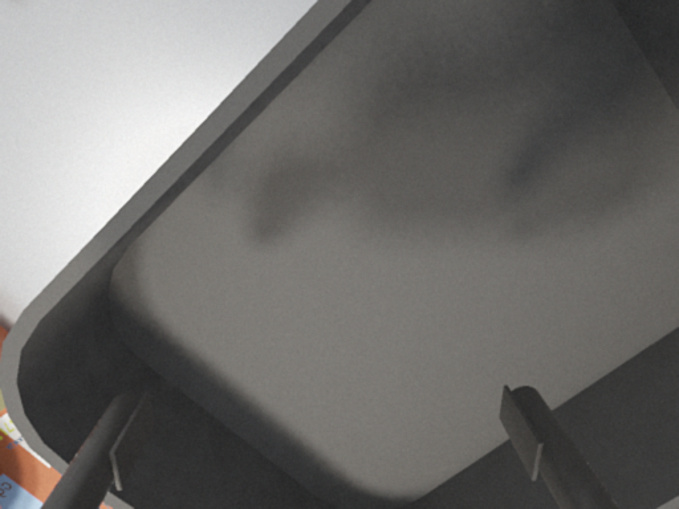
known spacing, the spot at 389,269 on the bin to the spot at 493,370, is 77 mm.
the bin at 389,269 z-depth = 204 mm
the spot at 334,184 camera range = 190 mm
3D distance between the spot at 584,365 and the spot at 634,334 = 27 mm
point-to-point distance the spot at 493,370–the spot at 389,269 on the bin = 77 mm
